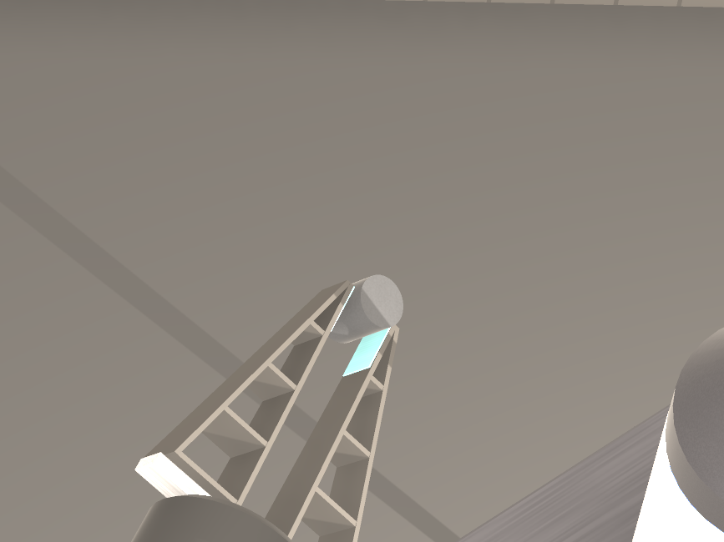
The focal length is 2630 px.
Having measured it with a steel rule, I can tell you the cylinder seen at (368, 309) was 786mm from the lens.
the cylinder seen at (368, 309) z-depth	786mm
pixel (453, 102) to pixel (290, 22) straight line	69mm
